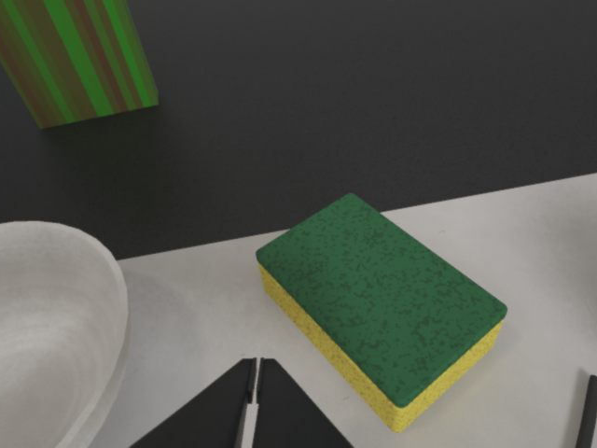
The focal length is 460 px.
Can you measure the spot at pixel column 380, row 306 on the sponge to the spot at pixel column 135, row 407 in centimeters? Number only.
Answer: 11.5
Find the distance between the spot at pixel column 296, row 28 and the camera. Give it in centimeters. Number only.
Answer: 230.8
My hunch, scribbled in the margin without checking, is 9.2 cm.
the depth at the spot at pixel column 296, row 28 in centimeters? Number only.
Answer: 230.8
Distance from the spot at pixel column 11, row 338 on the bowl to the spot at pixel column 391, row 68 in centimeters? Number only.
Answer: 193.5
